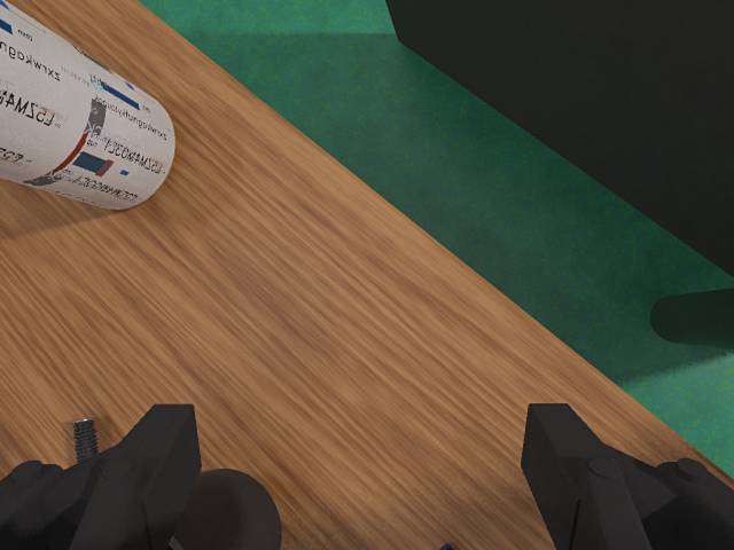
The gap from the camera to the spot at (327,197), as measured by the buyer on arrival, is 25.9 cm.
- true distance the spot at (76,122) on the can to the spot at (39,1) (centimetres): 16
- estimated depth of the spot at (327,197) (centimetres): 25.9
